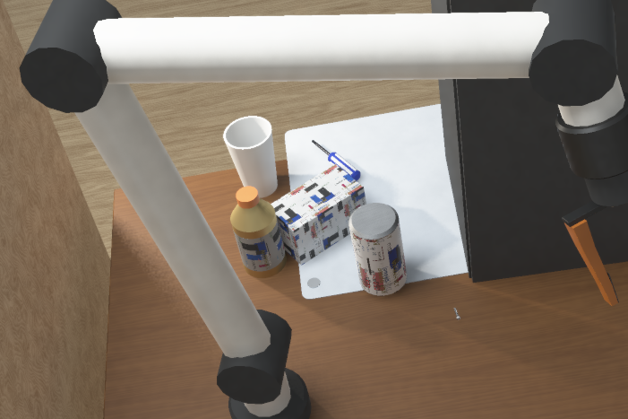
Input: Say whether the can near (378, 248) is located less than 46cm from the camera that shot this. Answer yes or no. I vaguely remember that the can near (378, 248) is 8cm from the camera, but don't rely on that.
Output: no
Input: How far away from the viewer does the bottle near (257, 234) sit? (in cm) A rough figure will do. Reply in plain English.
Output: I'd estimate 155cm.
